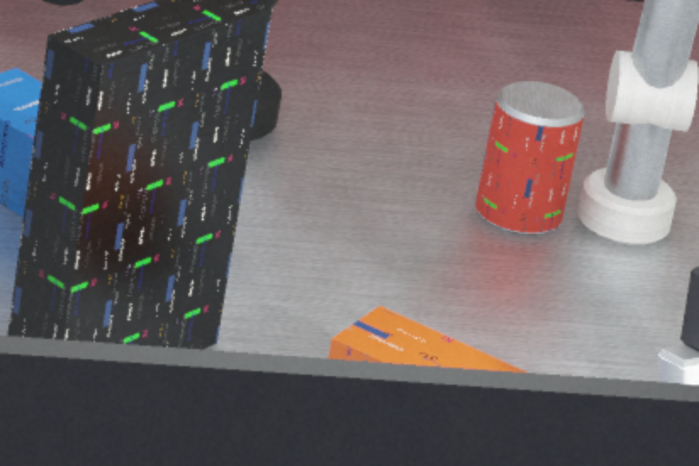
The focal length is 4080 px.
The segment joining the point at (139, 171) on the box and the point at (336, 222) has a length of 0.4 metres.
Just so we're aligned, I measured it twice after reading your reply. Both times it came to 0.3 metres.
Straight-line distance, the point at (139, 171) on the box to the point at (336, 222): 0.3 metres.
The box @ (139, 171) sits 2.2 metres from the camera.
